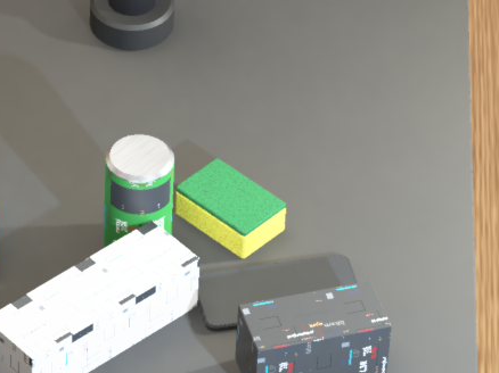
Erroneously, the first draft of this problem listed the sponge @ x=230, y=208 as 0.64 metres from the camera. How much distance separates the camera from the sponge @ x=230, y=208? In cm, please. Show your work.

Real size ≈ 6.8 cm
Endpoints: (211, 235), (249, 180)
Apparent size = √((249 - 211)² + (235 - 180)²) = 67 px
Focal length ≈ 3610 px
Depth = focal length · real size / apparent size = 3610 · 6.8 / 67 = 366.4 cm
